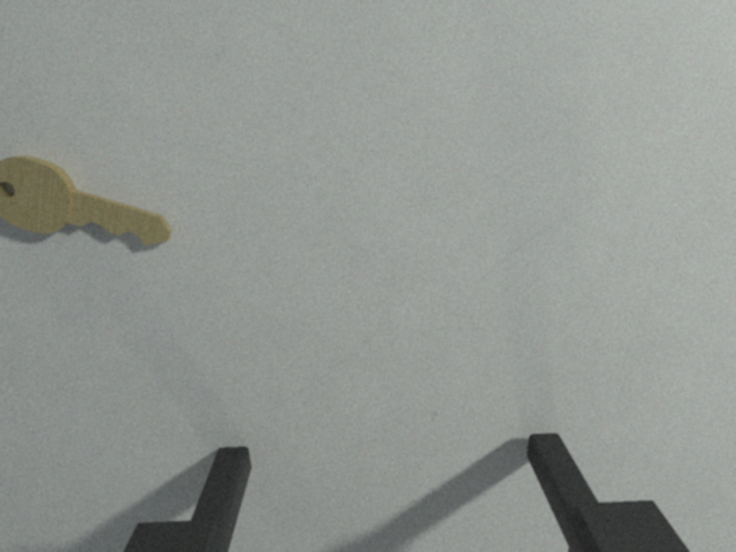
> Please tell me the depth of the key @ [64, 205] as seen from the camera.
11.7 centimetres
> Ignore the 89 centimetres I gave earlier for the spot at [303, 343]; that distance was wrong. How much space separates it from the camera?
13.9 centimetres
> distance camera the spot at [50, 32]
10.5 centimetres
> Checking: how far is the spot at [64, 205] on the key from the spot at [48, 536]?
12.7 centimetres
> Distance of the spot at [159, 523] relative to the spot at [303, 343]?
6 centimetres
